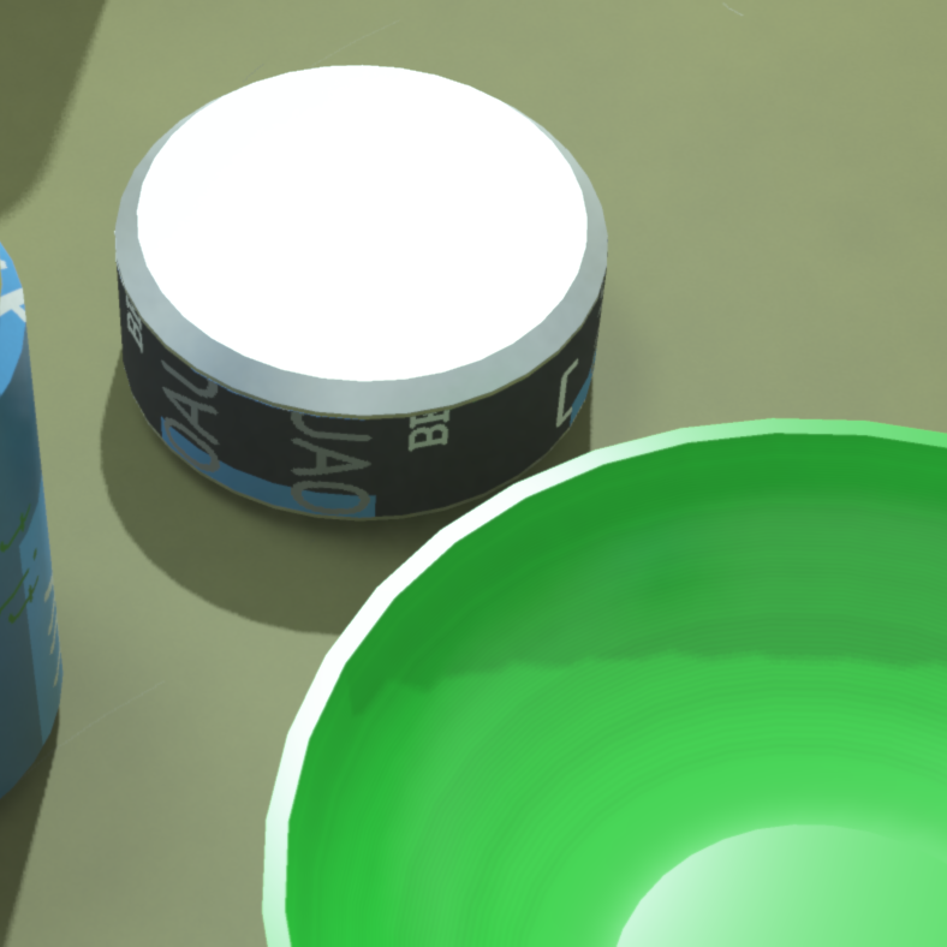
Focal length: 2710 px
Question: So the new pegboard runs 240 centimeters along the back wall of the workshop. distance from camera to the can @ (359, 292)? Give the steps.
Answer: Actual size ≈ 8.2 cm
Opposite edges: (118, 293), (602, 293)
Size in pixels = 602 − 118 = 484 px
Distance from the camera = focal length × actual size ÷ size in pixels = 2710 × 8.2 ÷ 484 = 45.9 cm
